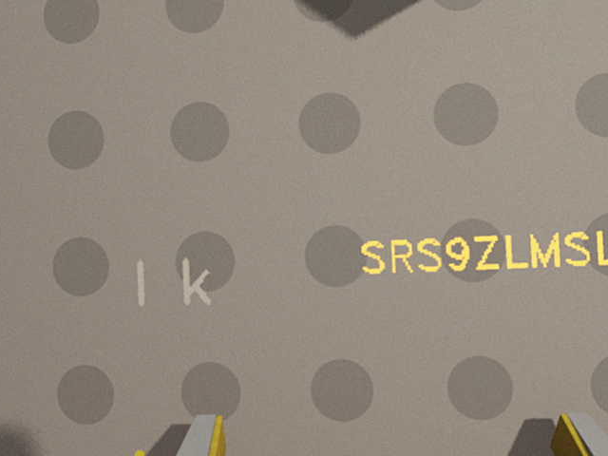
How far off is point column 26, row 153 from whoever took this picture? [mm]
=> 126 millimetres.
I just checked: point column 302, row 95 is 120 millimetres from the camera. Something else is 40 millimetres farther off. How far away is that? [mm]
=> 160 millimetres.
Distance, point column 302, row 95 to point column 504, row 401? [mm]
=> 83 millimetres.
